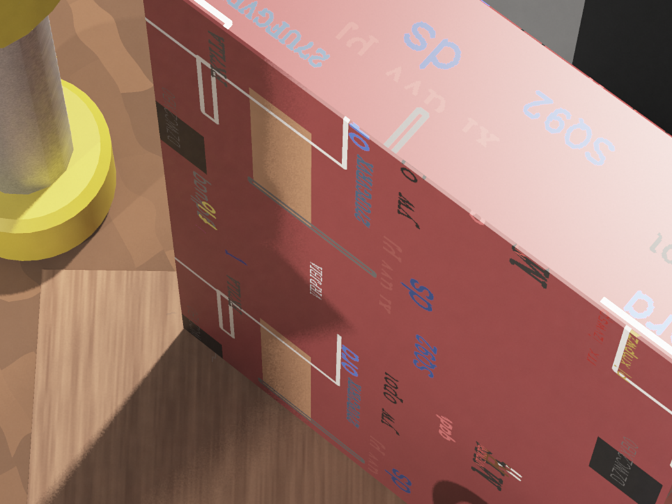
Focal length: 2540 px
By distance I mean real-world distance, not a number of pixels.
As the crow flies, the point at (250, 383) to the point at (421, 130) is 29.2 centimetres.
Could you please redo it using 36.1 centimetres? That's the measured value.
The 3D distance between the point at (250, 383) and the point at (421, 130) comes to 36.1 centimetres.
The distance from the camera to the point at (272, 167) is 97.7 centimetres.
